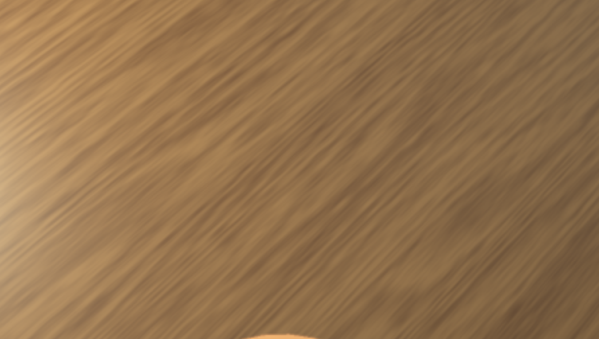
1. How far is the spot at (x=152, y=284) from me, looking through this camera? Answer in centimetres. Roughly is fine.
43cm.
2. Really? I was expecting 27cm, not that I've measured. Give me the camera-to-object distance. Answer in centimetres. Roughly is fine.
43cm.
